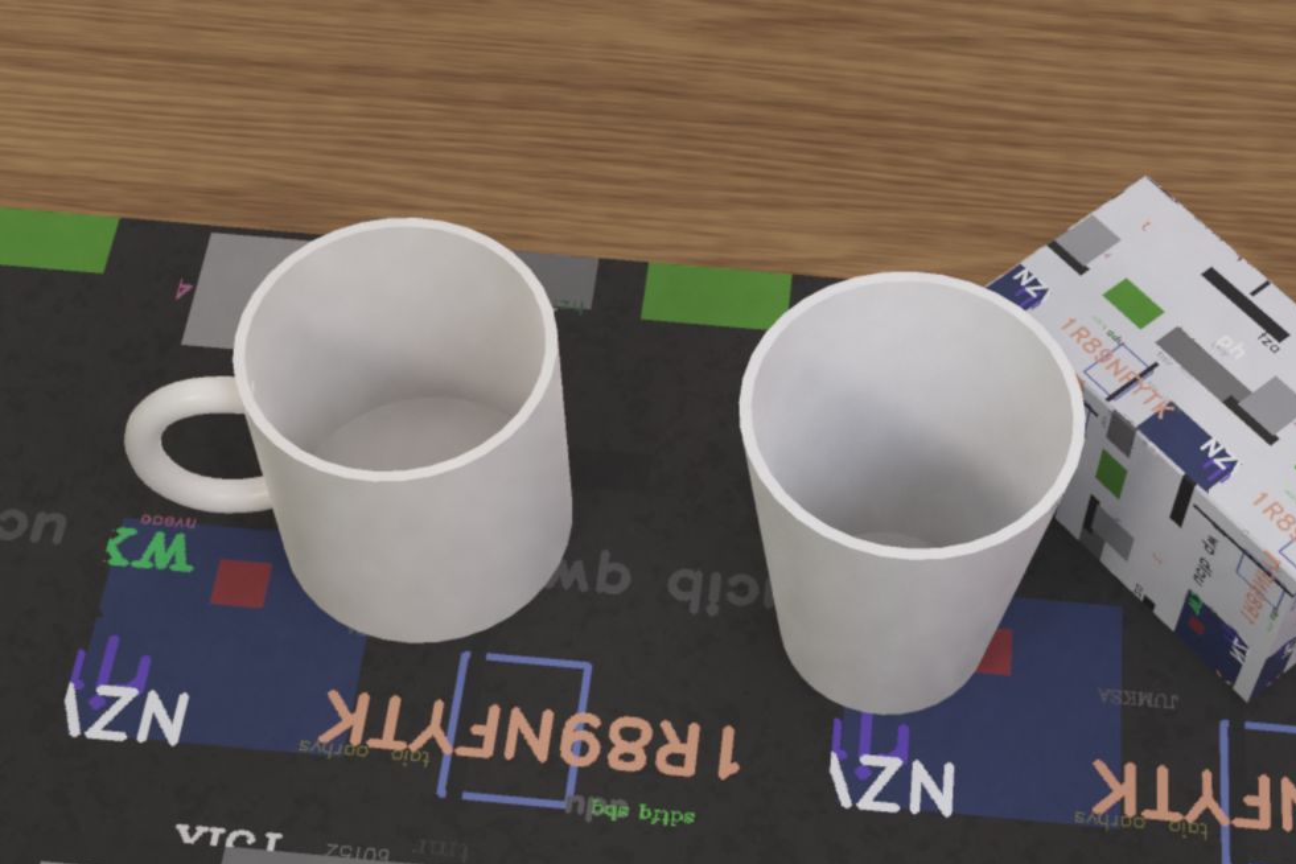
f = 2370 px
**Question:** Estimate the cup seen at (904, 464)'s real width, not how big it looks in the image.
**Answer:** 8.4 cm.

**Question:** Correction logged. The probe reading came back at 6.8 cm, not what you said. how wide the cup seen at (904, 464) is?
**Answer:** 6.8 cm.

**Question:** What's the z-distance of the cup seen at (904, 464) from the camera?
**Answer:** 55.9 cm.

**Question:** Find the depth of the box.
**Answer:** 53 cm.

